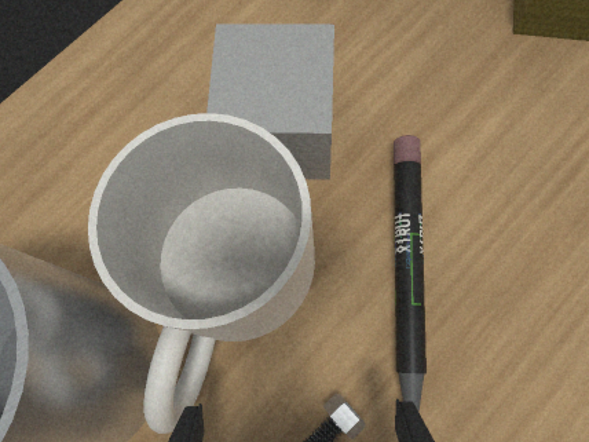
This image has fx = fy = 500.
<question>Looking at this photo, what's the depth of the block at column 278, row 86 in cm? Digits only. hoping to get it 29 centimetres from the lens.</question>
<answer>21.2</answer>
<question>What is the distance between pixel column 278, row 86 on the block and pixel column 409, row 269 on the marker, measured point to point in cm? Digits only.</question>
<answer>9.9</answer>
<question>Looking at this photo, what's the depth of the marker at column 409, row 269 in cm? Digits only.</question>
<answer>22.7</answer>
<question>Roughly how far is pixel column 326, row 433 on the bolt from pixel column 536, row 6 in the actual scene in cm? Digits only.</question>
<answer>22.7</answer>
